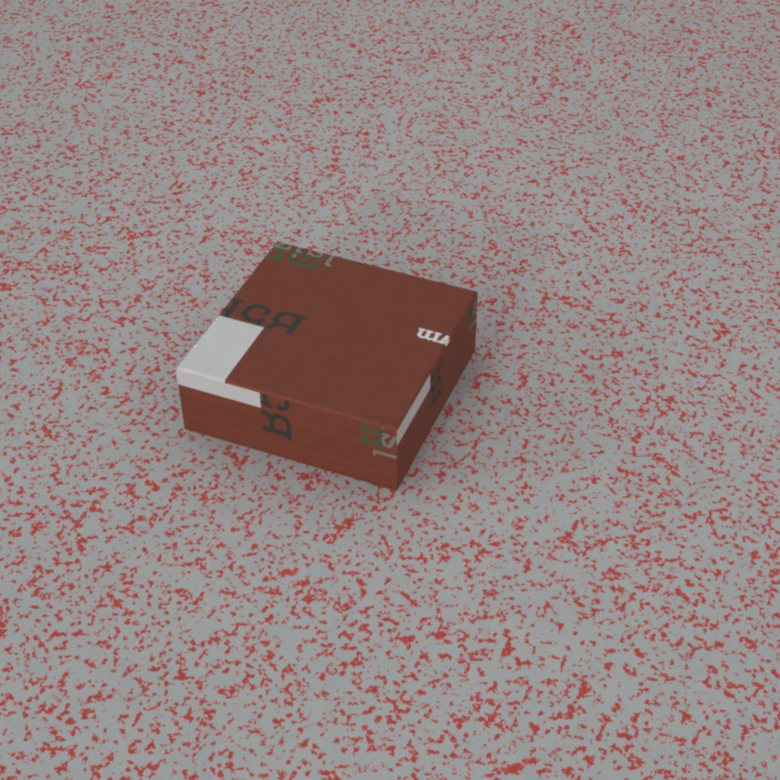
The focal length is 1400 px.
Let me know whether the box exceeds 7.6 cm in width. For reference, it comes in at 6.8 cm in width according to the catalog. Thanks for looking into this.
No.

